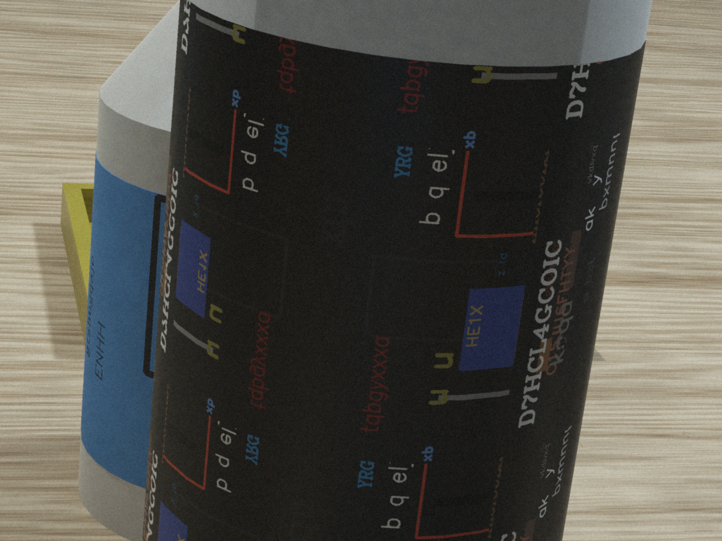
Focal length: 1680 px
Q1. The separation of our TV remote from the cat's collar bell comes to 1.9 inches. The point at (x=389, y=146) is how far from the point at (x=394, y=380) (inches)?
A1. ~1.5 inches

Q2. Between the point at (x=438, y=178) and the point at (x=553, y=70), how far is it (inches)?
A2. ~0.9 inches

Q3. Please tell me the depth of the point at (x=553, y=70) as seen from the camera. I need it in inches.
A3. ~9.7 inches

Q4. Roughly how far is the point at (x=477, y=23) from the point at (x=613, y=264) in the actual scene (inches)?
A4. ~15.6 inches

